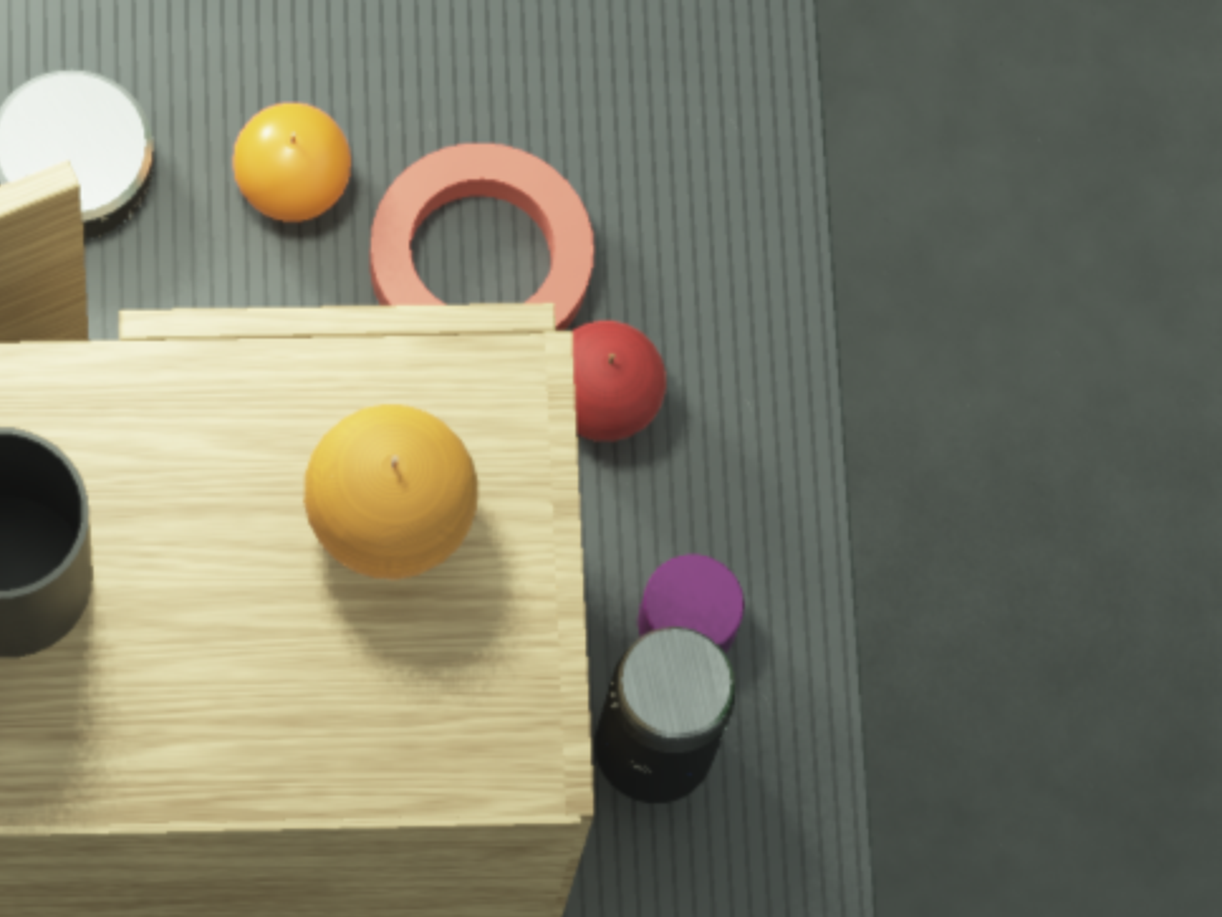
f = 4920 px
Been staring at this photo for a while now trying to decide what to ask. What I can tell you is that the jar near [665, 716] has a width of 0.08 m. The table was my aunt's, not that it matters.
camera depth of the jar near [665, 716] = 3.24 m
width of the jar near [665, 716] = 0.08 m
